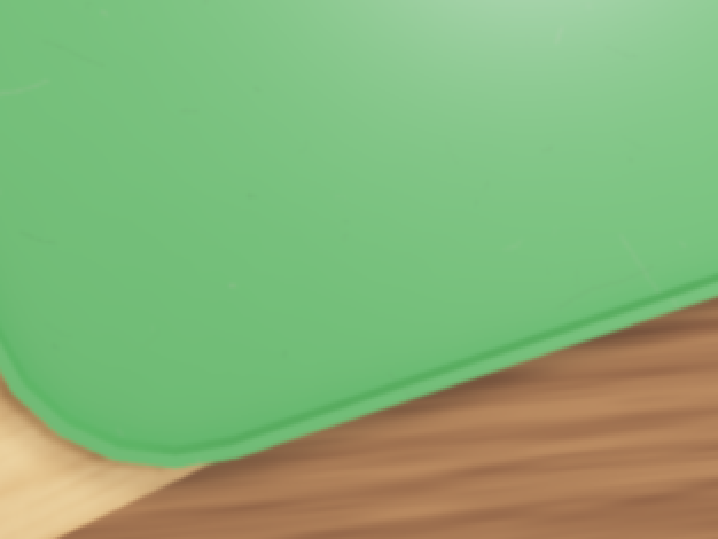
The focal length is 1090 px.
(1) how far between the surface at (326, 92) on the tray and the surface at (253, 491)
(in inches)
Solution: about 5.2 in
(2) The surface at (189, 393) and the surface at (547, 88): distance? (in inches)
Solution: about 6 in
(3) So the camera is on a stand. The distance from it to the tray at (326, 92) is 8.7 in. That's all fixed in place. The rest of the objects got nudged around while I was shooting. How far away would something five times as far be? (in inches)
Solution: 43.5 in
